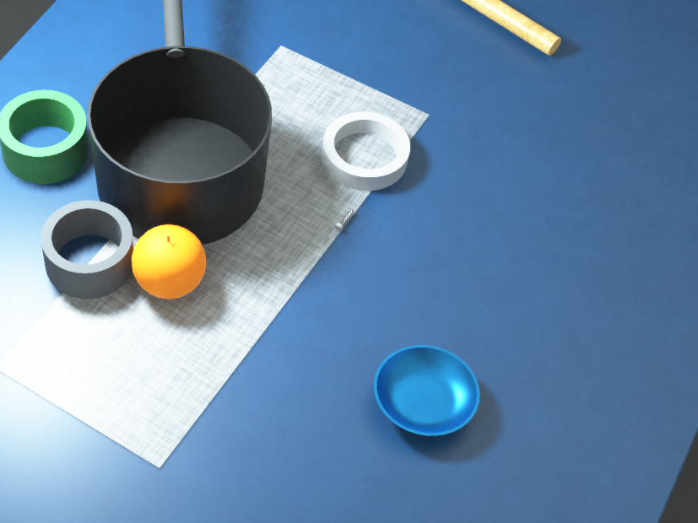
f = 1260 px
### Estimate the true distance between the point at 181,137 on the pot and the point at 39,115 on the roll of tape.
0.17 m

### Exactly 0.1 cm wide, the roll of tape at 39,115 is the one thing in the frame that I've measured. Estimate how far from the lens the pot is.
1.5 m

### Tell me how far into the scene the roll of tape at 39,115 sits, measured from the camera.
1.5 m

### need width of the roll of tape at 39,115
Roughly 0.1 m. The 0.1 cm figure must have the wrong number or unit.

